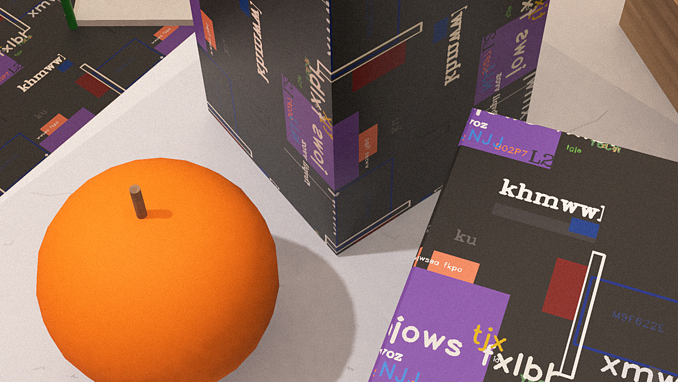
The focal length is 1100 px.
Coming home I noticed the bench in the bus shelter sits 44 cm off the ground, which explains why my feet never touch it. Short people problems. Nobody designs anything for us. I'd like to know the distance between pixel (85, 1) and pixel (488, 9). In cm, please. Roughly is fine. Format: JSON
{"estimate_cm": 139}
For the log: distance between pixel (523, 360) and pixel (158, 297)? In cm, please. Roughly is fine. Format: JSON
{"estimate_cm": 8}
